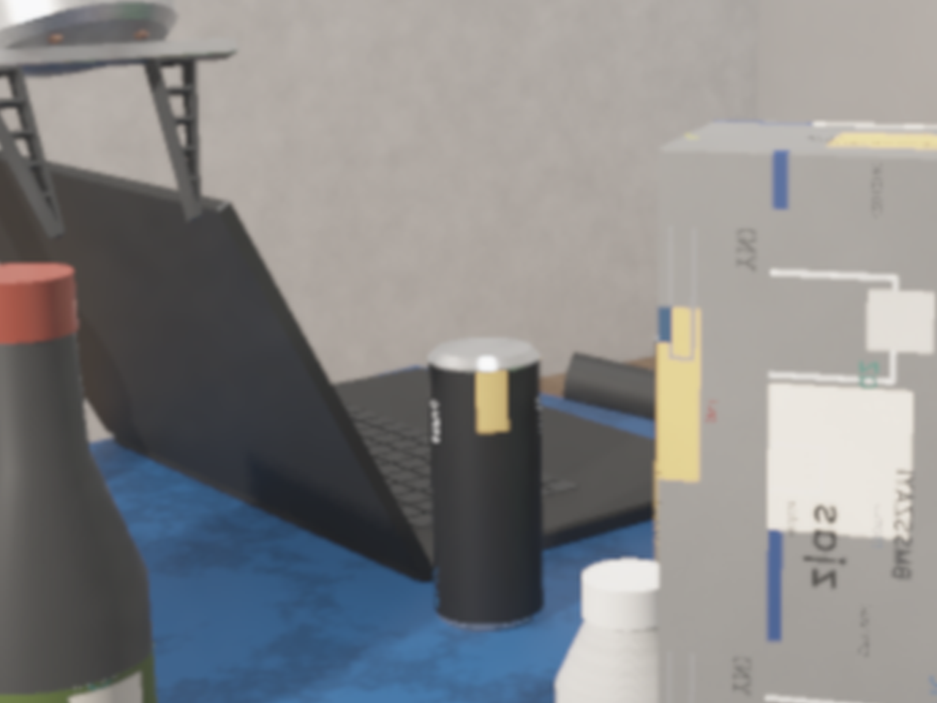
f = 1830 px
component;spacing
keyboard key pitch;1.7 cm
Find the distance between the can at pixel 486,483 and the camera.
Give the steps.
Real size ≈ 5.1 cm
Edges: (432, 485), (541, 484)
Size in pixels = sqrt((541 - 432)^2 + (485 - 484)^2) = 109 px
Depth = focal length * real size / size in pixels = 1830 * 5.1 / 109 = 85.6 cm
